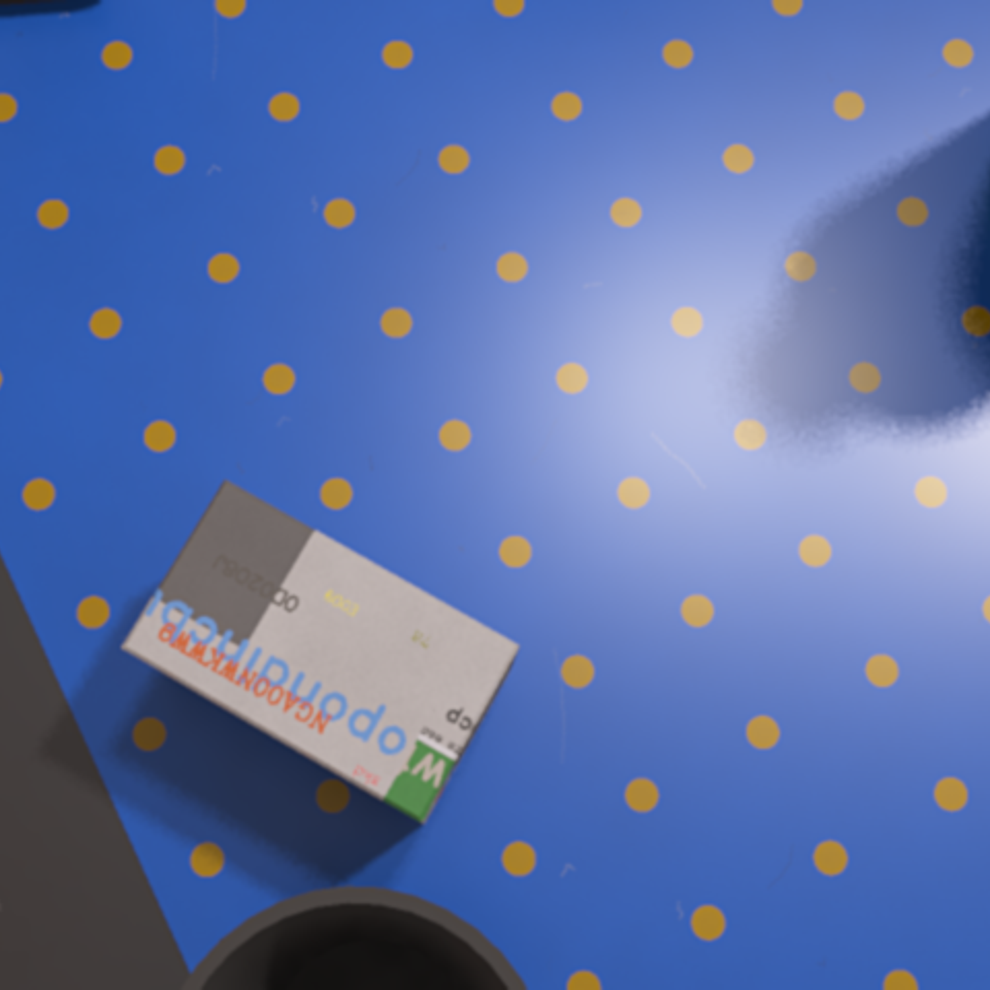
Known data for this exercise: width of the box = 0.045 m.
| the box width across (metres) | 0.045 |
